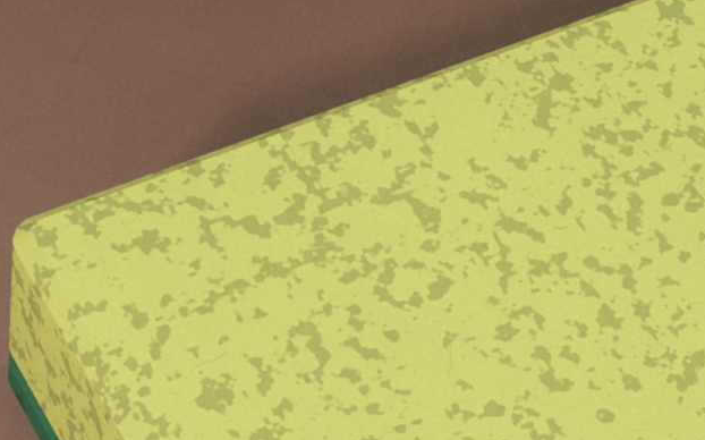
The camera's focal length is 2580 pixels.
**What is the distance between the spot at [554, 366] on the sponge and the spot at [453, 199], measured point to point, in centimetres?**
about 2.4 cm

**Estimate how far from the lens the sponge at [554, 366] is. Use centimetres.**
about 28.2 cm

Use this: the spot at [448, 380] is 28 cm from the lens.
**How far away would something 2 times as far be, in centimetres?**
56 cm

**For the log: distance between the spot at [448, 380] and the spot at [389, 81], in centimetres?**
about 7.4 cm

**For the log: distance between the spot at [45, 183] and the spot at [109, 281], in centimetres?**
about 4.8 cm

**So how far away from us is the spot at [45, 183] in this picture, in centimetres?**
about 32.7 cm

